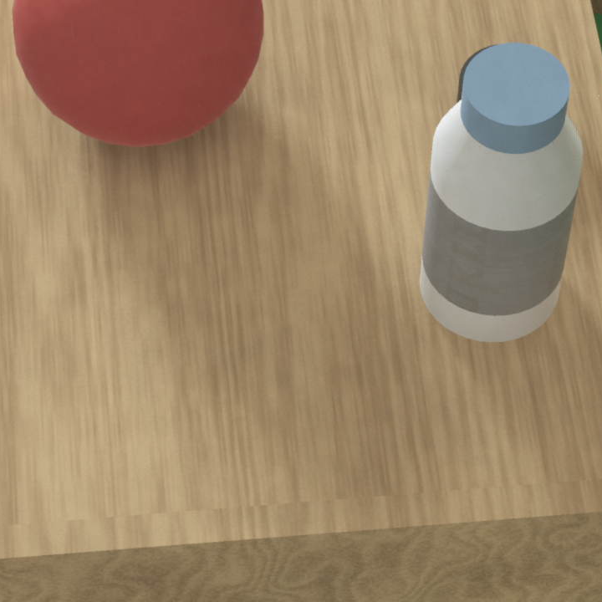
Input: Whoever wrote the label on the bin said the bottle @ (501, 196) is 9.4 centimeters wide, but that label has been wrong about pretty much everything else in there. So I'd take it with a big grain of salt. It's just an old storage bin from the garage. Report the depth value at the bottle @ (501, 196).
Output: 71.3 centimeters.
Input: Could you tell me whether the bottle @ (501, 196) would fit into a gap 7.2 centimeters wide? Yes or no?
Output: Yes.
